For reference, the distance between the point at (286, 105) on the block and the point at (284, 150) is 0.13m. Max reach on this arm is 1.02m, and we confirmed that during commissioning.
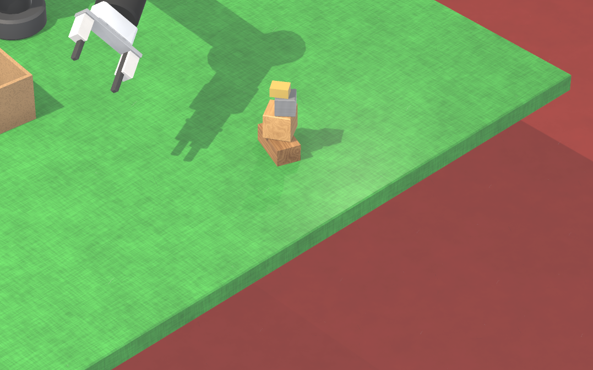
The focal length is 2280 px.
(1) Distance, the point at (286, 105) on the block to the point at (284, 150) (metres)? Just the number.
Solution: 0.13
